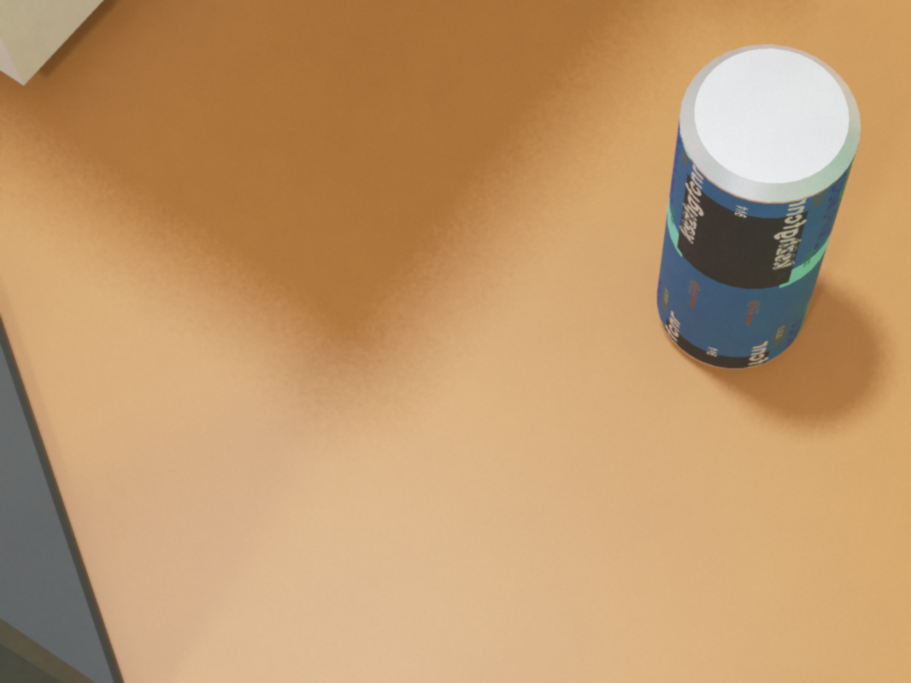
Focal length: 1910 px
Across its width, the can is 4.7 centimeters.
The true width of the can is 4.7 centimeters.
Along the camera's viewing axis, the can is 50.7 centimeters out.
